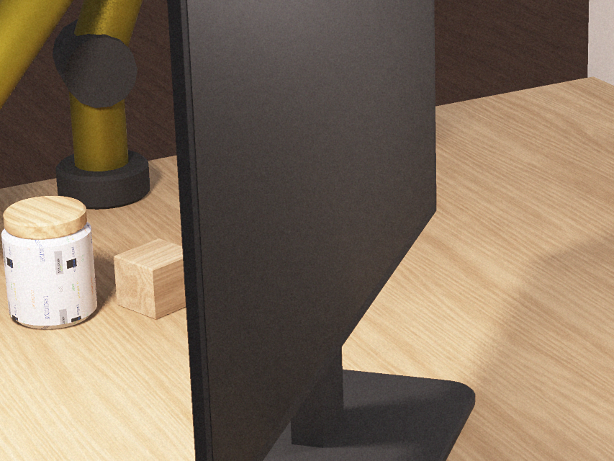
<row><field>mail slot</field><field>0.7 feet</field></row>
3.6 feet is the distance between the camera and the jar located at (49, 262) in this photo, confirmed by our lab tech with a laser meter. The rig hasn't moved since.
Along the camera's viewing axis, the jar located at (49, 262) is 3.6 feet out.
